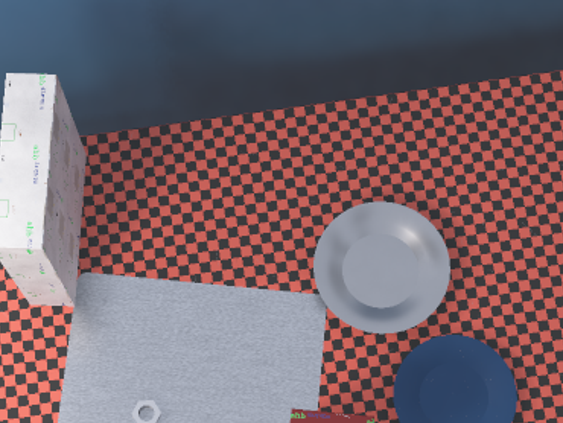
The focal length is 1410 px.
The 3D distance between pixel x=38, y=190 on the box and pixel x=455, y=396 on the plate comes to 0.59 meters.
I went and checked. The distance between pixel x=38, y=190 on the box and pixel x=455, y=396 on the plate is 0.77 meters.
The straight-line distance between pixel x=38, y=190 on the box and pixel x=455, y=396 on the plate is 0.77 meters.
